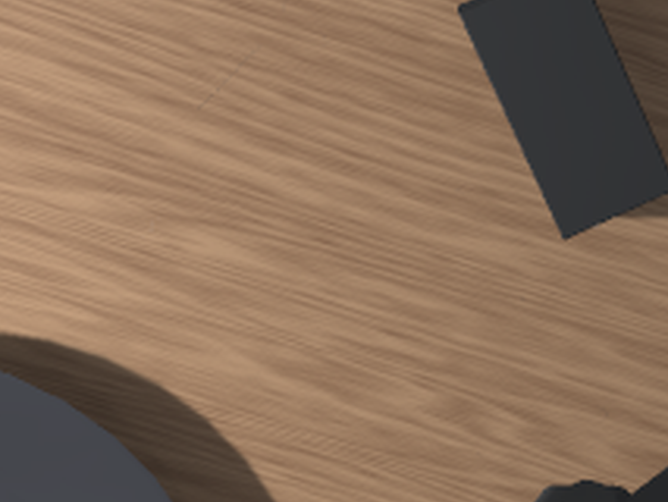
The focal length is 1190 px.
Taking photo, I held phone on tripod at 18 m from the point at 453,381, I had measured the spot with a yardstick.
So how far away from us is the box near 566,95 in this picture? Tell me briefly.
Maybe 15.4 in.

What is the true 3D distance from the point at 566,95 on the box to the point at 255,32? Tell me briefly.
About 4.5 in, straight-line.

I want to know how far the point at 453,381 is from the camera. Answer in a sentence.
It looks closer to 18 in, so I'd double-check that 18 m.

